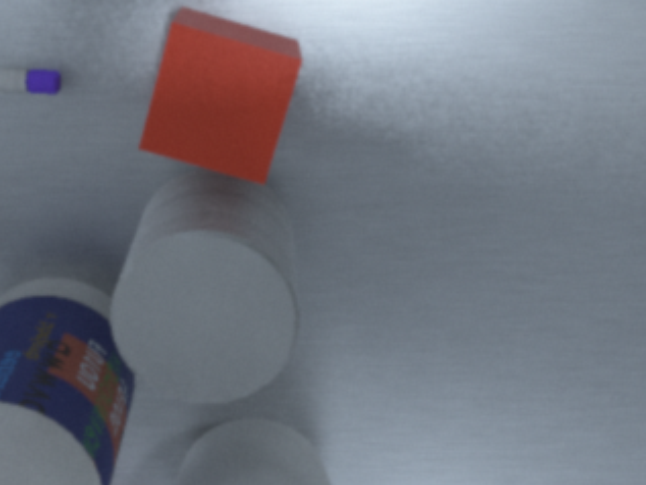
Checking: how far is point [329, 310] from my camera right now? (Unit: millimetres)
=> 339 millimeters
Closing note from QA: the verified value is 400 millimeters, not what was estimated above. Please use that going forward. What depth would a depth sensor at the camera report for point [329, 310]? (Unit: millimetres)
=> 400 millimeters
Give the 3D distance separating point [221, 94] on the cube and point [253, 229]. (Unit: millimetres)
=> 45 millimeters
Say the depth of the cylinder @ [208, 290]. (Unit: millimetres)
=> 313 millimeters
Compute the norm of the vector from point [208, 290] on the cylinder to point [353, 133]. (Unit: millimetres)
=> 96 millimeters
